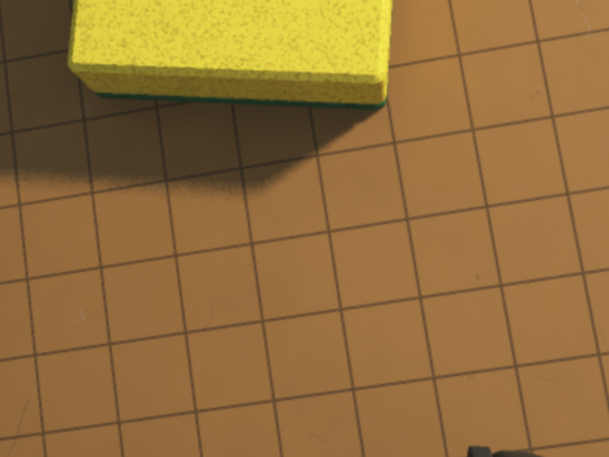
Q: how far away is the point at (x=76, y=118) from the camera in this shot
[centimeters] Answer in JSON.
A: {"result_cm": 35}
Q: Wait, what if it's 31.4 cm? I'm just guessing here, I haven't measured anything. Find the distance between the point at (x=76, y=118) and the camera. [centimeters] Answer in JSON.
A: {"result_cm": 35}
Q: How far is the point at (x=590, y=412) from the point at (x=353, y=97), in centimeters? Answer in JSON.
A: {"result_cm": 11.3}
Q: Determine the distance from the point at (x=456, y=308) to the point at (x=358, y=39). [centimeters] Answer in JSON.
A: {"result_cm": 8.4}
